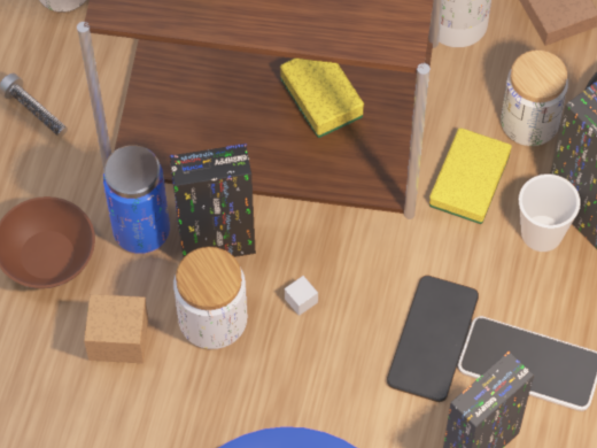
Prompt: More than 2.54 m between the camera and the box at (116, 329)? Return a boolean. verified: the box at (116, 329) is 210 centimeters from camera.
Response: False

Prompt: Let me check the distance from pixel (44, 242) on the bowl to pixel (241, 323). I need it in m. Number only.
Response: 0.25

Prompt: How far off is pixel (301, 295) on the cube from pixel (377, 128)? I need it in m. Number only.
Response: 0.23

